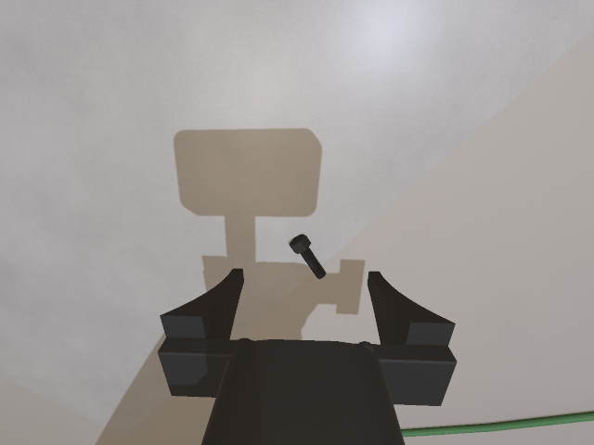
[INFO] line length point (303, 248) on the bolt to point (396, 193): 53 mm
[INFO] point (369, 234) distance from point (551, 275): 100 mm
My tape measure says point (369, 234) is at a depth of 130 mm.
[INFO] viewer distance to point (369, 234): 130 mm
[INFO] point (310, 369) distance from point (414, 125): 101 mm
